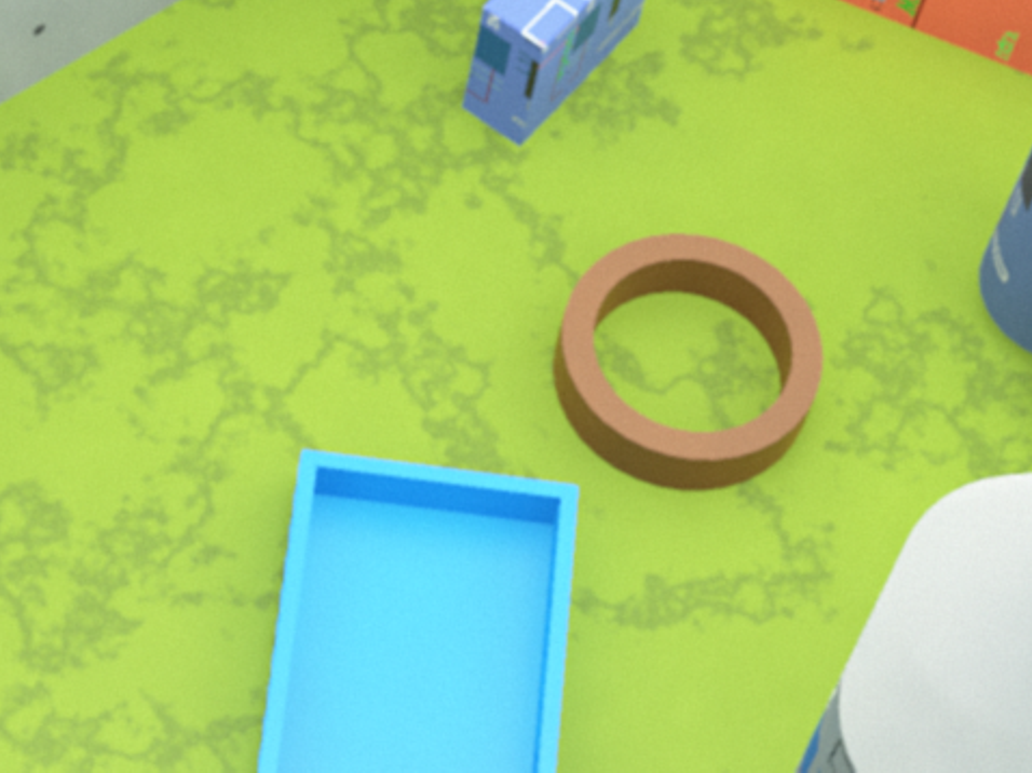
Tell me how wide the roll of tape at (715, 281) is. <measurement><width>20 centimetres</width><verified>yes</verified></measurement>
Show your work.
Physical span = 20.0 cm (from the question)
So the width is 20.0 cm.
